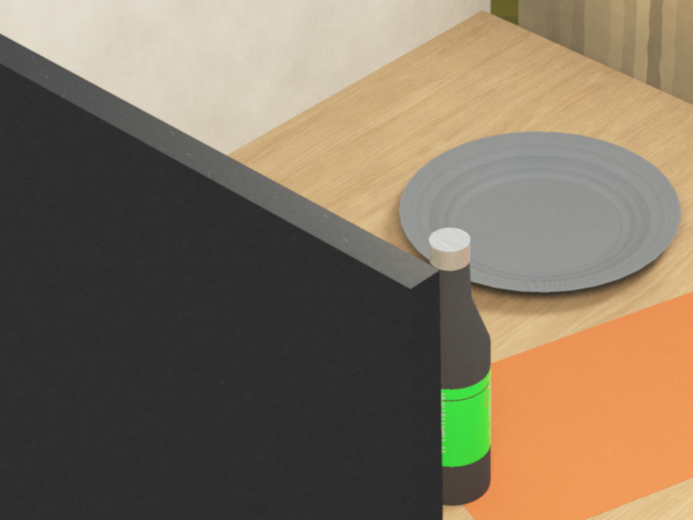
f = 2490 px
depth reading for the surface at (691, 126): 234 centimetres
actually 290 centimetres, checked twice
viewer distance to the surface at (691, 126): 290 centimetres
